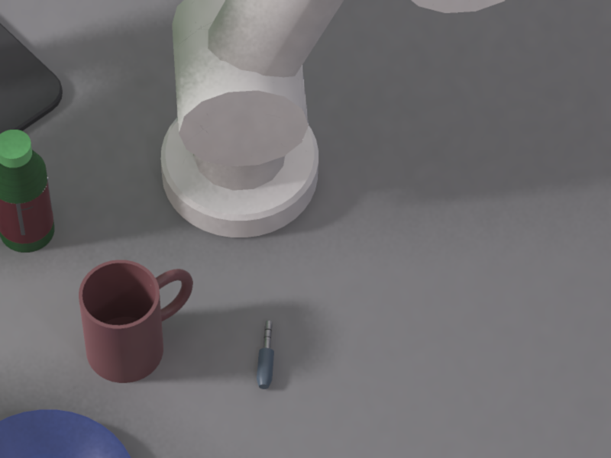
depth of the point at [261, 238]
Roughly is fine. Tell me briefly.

I'd say 182 cm.

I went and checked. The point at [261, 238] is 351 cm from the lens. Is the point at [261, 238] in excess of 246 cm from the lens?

yes

